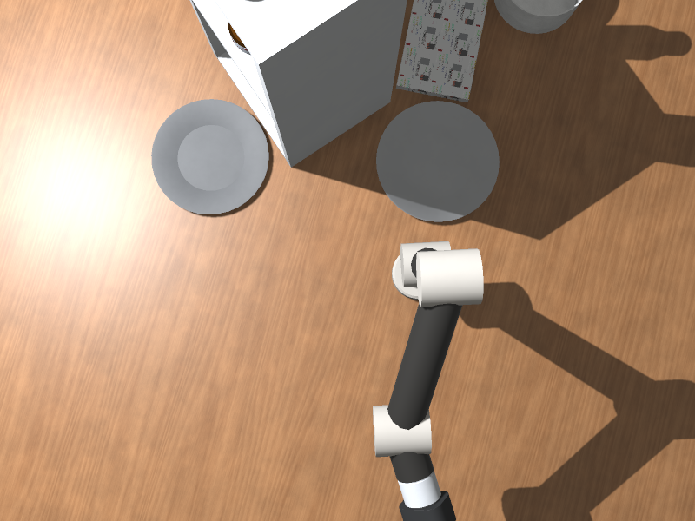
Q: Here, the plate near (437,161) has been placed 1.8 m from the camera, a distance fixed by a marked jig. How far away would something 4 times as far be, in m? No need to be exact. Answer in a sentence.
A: That comes to 7.2 m.
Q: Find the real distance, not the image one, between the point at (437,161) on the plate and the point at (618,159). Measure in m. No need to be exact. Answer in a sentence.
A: It comes to 0.4 m.
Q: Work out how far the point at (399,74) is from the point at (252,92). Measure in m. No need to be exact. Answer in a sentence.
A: It comes to 0.3 m.
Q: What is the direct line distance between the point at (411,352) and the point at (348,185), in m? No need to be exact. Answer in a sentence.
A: It comes to 0.6 m.
